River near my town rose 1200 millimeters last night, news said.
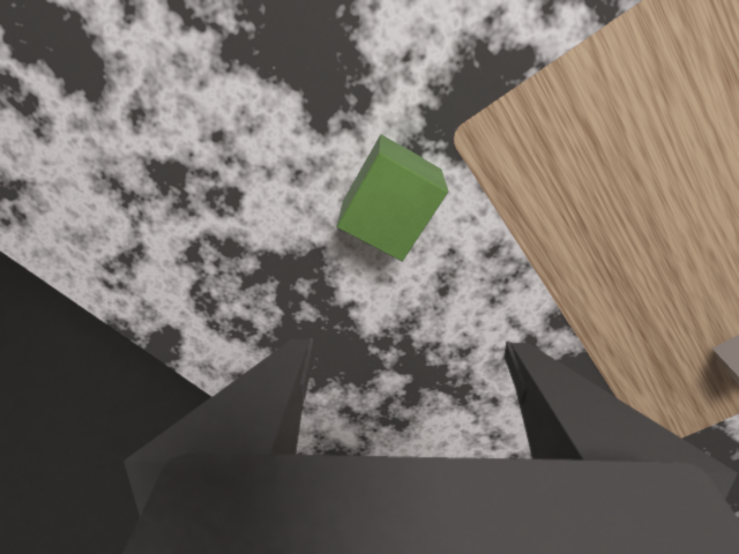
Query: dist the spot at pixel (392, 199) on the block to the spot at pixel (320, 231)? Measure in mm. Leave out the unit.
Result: 73
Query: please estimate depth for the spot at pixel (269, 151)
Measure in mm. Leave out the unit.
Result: 309
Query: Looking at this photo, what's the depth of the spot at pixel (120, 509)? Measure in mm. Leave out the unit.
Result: 513
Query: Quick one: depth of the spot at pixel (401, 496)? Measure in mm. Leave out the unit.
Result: 80
